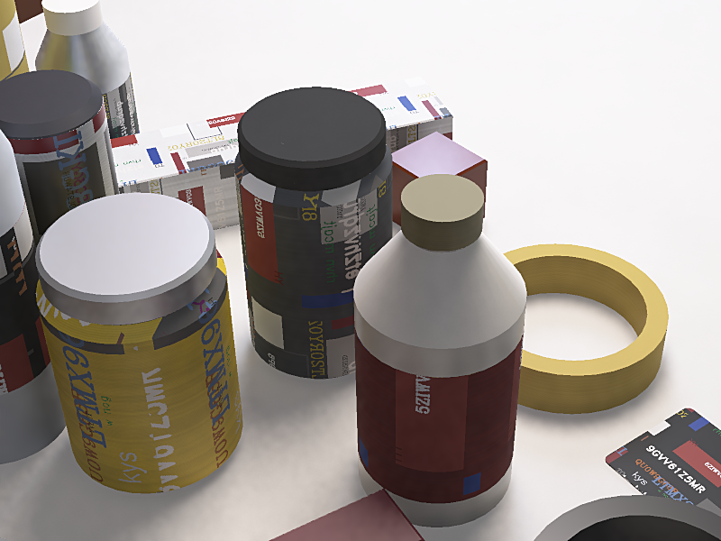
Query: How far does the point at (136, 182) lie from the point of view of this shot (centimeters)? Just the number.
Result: 63.4
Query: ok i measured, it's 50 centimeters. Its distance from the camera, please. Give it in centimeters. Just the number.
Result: 50
